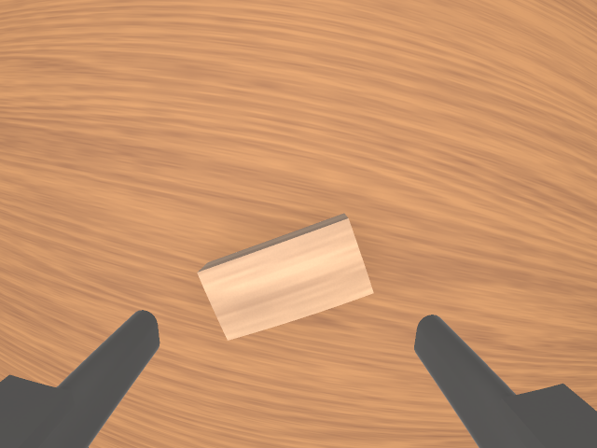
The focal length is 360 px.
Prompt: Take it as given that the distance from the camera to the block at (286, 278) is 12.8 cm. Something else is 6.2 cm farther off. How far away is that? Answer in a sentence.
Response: Going by the figure you gave, it's 19 cm.

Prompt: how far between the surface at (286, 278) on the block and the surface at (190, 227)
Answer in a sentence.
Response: The surface at (286, 278) on the block and the surface at (190, 227) are 4.6 cm apart.

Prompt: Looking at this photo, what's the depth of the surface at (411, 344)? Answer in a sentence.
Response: Relative to the camera, the surface at (411, 344) sits at a depth of 14.7 cm.

